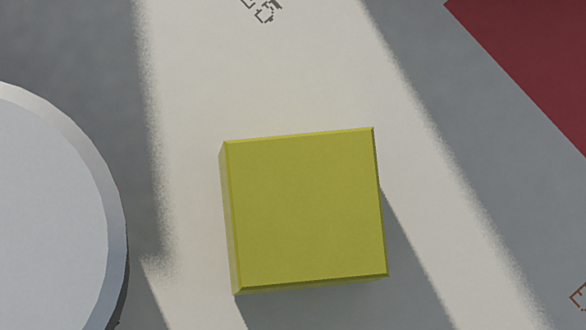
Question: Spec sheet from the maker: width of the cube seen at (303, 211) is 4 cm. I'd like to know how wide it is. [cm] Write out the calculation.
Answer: True span = 4.0 cm (given)
There's nothing to calculate: the width is 4.0 cm.
